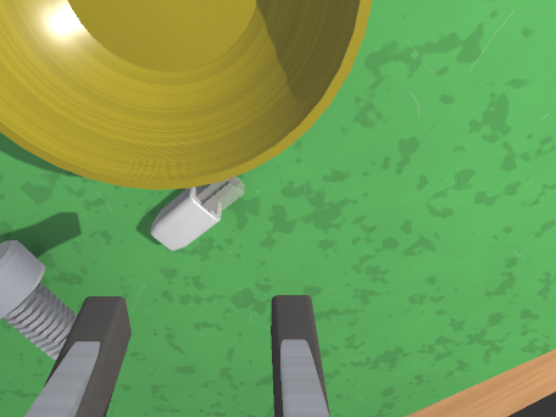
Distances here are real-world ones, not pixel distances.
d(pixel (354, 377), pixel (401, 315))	2 in
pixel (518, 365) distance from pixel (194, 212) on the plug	8 in
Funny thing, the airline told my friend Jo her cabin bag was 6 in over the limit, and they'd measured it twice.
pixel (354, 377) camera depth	10 in
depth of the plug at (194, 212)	7 in
